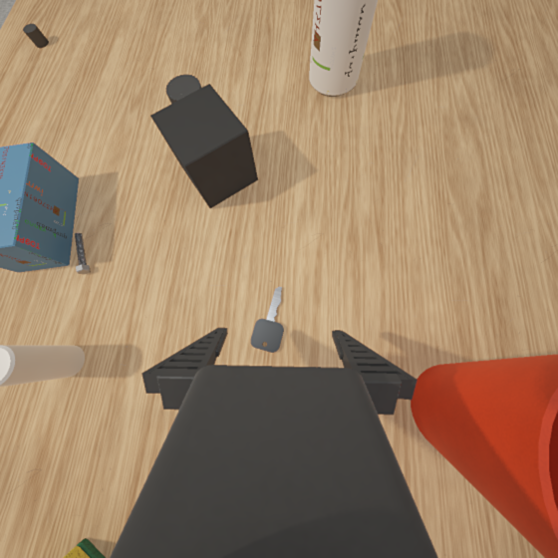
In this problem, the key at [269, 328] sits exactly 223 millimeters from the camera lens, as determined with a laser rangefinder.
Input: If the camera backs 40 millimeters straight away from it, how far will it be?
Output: Going by the figure you gave, it's 263 millimeters.
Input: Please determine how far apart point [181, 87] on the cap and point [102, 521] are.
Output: I get 434 millimeters.
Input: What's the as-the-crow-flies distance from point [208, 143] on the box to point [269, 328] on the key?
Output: 168 millimeters
